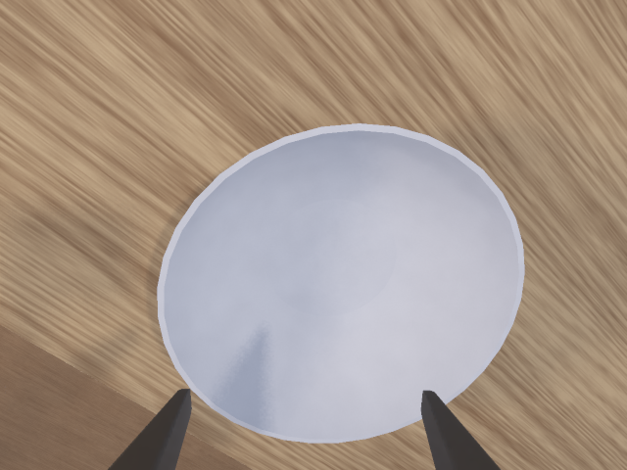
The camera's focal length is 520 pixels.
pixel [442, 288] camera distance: 30 cm
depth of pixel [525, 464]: 41 cm
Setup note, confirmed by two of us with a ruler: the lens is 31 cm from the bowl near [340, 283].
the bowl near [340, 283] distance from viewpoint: 31 cm
